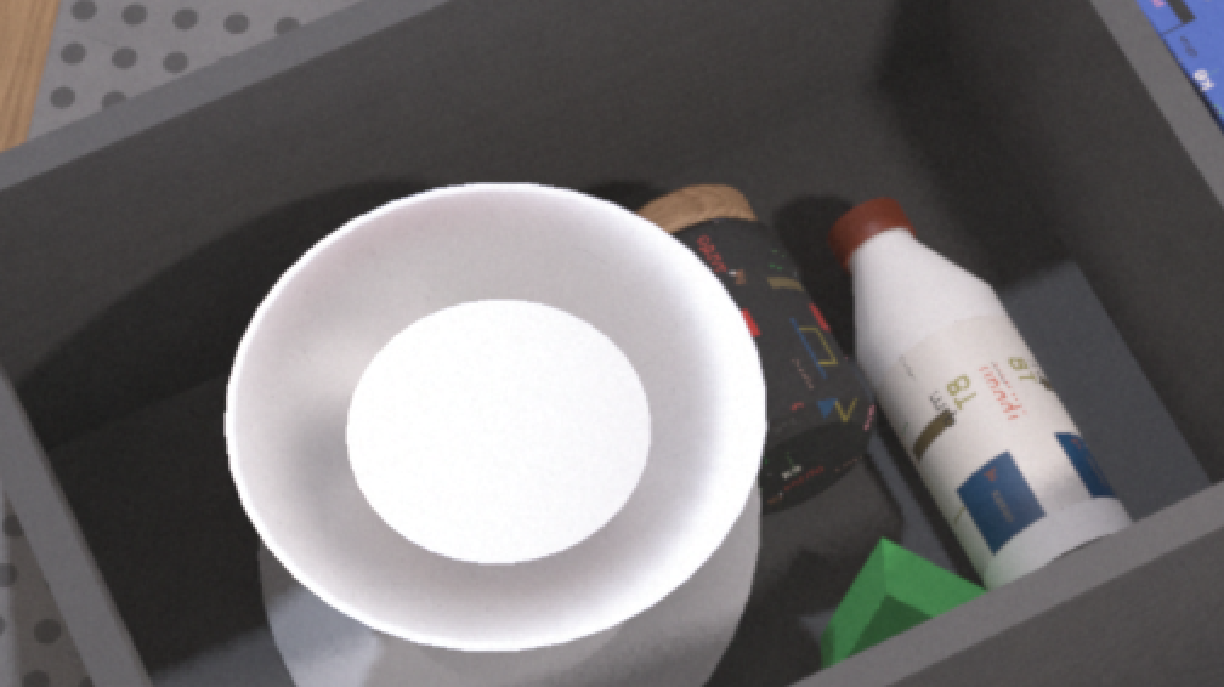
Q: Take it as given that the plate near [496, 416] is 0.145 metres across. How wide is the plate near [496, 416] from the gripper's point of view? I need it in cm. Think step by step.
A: Physical span ≈ 14.5 cm (given)
So the width is 14.5 cm.
